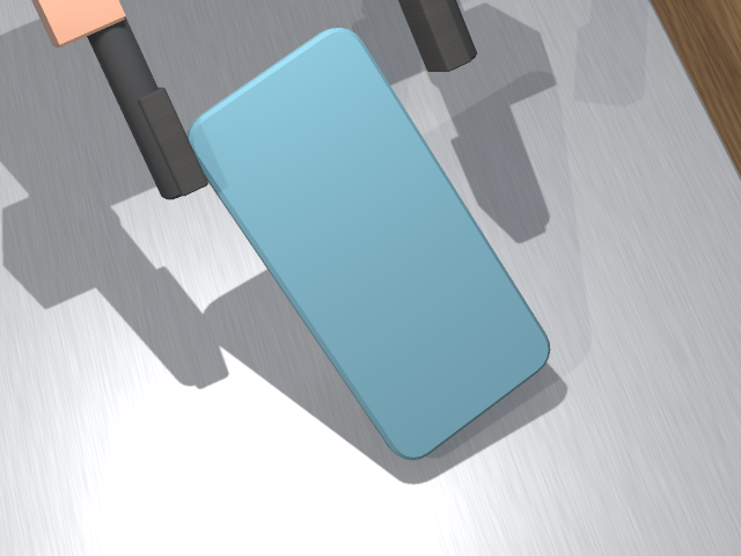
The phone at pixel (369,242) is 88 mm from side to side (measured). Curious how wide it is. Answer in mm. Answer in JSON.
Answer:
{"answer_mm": 88}
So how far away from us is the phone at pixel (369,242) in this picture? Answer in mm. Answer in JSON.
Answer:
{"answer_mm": 656}
